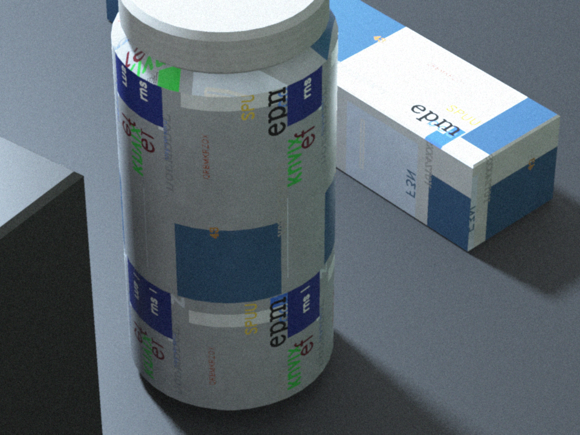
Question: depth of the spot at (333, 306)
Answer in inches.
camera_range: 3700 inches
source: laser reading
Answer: About 29.8 inches, going by the photo. Is 3700 inches a typo?

